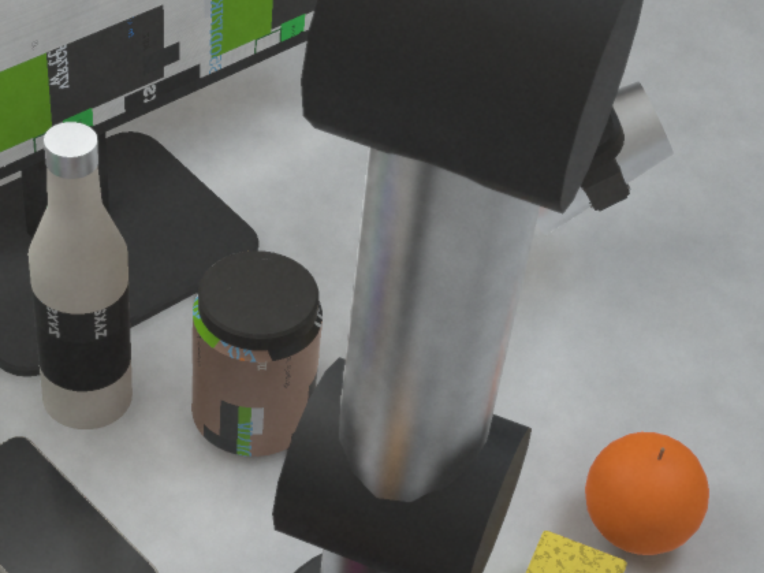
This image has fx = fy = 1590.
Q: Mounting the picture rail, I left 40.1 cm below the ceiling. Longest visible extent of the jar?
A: about 13.8 cm
